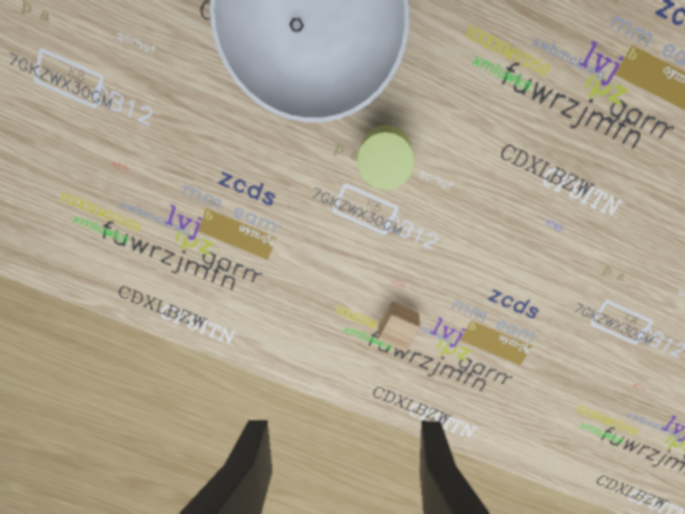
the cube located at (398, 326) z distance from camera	17.4 inches.
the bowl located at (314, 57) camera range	15.5 inches.
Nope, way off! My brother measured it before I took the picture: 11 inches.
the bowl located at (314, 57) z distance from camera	11 inches.
